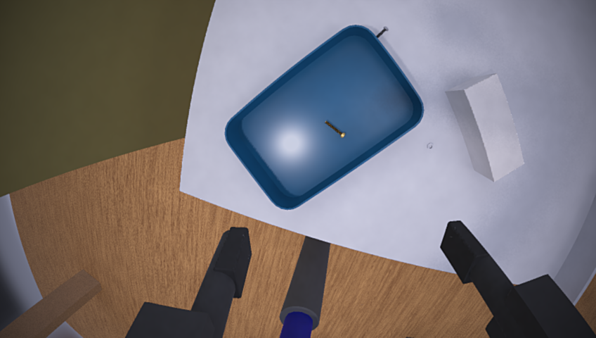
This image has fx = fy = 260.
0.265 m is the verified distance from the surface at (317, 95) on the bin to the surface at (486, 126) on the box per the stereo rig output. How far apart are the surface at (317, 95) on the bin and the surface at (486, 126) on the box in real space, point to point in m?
0.265 metres
